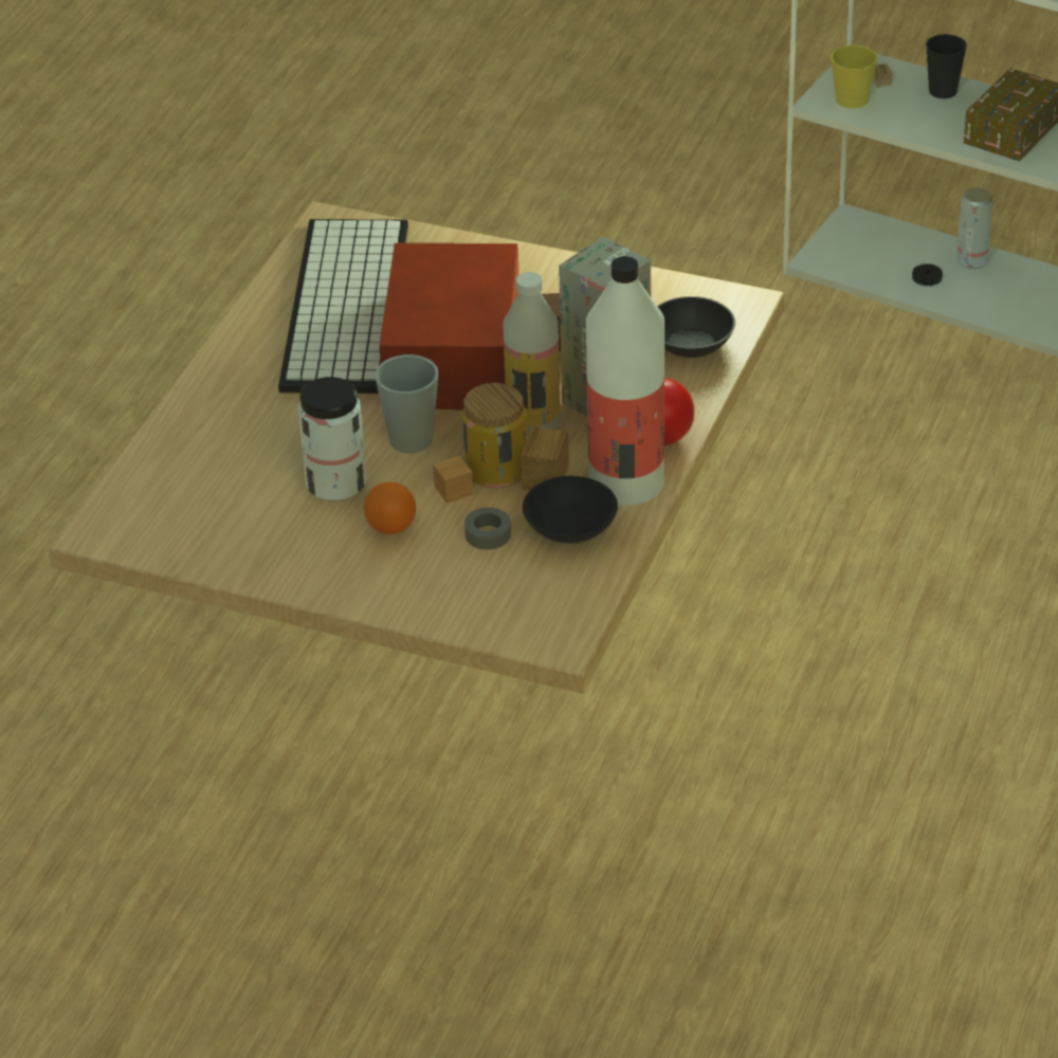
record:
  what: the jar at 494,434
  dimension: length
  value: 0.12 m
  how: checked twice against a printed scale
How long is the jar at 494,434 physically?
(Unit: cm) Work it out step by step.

Physical span ≈ 12.0 cm (from the question)
Answer: 12.0 cm
